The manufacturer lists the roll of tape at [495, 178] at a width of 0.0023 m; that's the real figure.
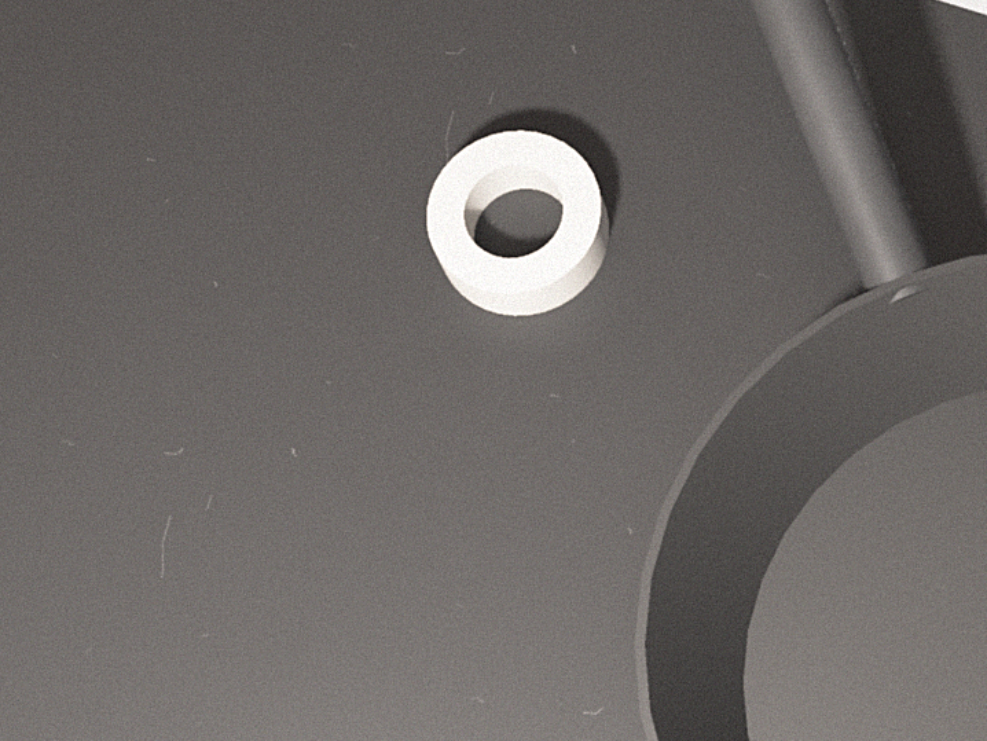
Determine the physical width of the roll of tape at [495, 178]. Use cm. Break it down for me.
0.0023 m can't be right, so I'll go by the picture.
Distance ≈ 133.6 cm
Opposite edges: (437, 254), (598, 192)
Size in pixels = sqrt((598 - 437)^2 + (254 - 192)^2) = 173 px
Focal length ≈ 4250 px
Actual size = distance * size in pixels / focal length = 133.6 * 173 / 4250 = 5.4 cm
